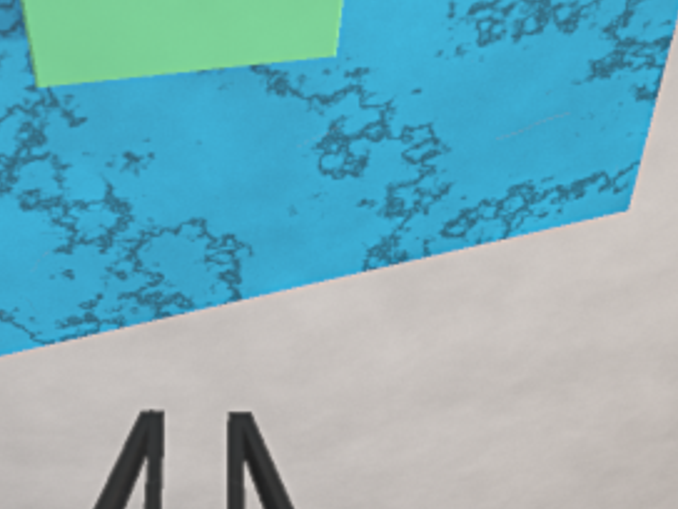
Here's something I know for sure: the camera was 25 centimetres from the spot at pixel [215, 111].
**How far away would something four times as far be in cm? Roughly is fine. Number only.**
100

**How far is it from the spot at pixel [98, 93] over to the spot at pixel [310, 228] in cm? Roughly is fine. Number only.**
9

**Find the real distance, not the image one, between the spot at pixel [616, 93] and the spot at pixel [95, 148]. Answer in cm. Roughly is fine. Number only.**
16

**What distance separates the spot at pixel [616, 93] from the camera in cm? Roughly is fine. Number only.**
29

